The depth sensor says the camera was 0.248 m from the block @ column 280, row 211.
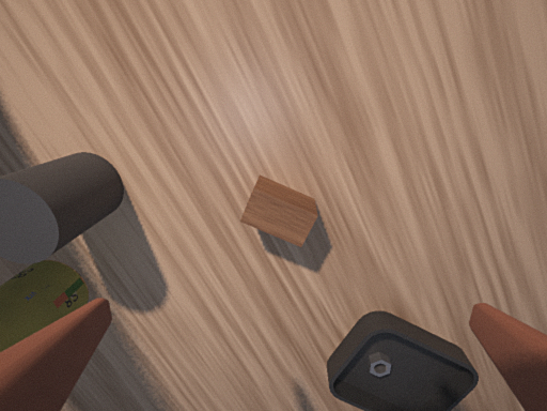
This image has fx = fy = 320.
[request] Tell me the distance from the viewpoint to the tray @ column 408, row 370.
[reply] 0.344 m
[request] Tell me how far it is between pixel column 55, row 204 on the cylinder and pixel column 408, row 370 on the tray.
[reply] 0.367 m
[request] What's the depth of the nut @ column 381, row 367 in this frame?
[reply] 0.338 m
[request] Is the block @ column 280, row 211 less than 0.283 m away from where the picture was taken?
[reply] yes
